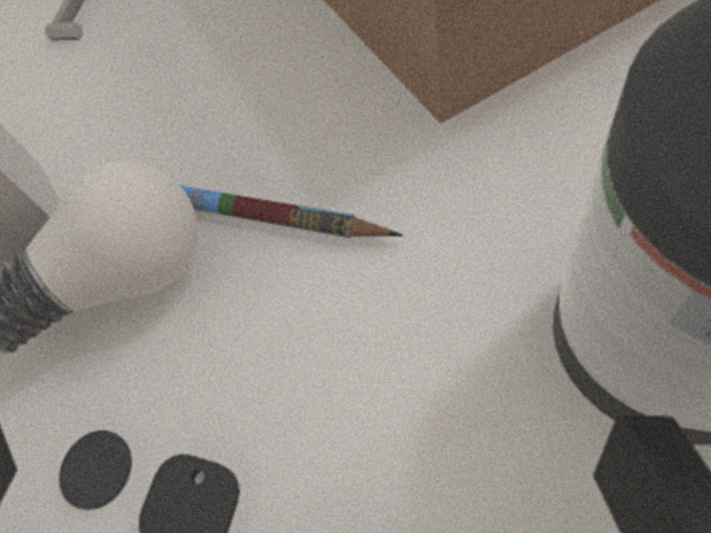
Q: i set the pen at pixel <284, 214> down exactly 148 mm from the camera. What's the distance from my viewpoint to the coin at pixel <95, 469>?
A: 127 mm.
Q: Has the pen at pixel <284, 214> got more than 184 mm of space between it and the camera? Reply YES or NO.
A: NO.
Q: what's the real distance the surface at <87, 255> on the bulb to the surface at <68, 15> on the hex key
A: 131 mm.
